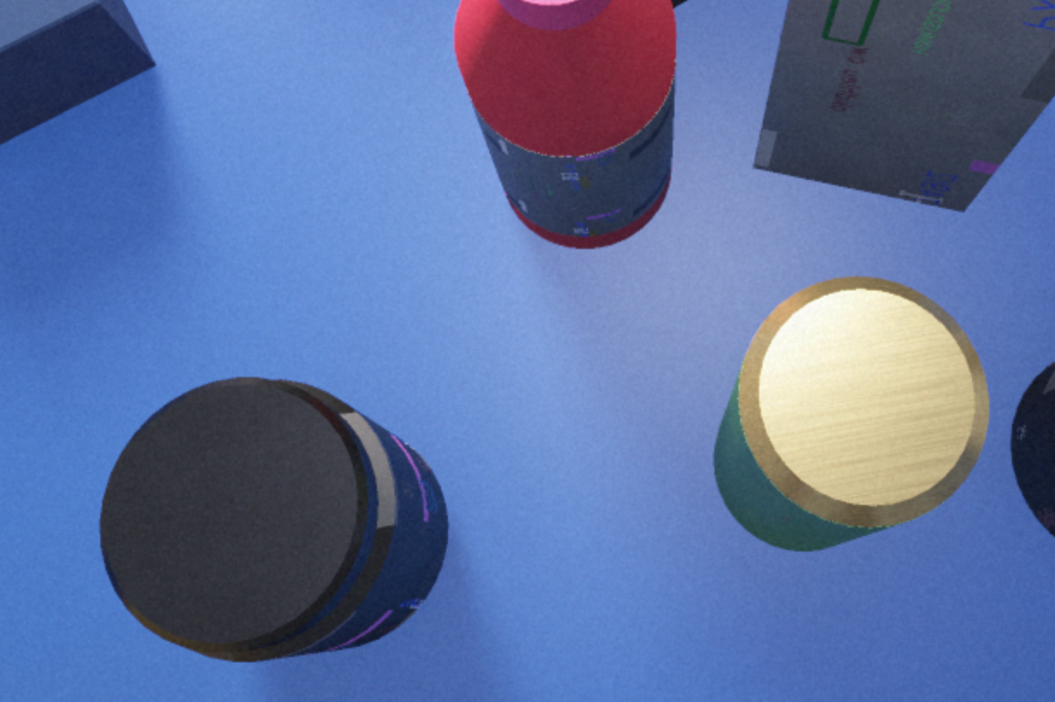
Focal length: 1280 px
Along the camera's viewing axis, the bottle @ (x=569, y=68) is 11.9 inches out.
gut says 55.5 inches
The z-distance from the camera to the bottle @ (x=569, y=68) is 11.9 inches.
